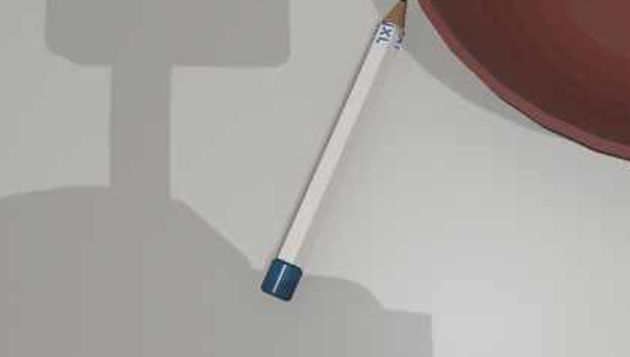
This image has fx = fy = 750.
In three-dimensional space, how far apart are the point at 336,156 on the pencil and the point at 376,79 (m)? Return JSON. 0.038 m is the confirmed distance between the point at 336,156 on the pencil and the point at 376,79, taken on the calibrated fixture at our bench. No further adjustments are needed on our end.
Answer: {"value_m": 0.038}
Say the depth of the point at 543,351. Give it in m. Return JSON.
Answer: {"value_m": 0.283}
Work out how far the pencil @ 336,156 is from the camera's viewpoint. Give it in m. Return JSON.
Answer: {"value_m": 0.309}
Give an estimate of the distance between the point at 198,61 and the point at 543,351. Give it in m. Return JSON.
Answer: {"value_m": 0.197}
